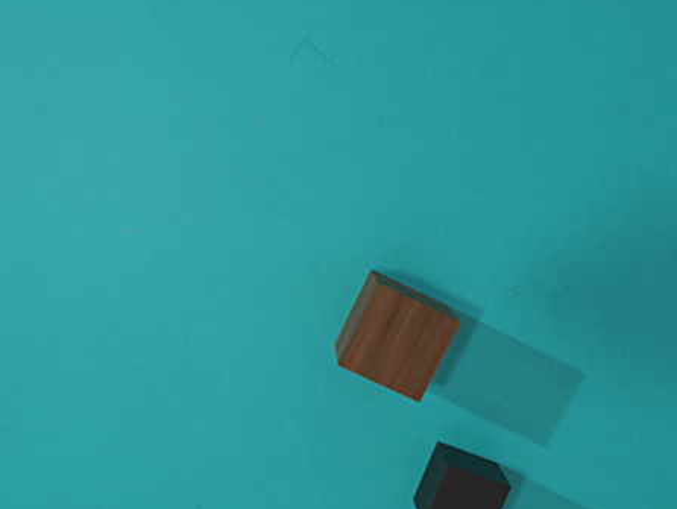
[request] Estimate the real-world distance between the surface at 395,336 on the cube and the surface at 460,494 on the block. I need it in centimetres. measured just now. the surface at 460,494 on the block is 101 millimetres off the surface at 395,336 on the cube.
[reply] 10.1 cm
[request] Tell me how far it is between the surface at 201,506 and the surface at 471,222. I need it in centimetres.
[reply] about 23.2 cm
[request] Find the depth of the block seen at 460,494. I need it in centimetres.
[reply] about 49.1 cm
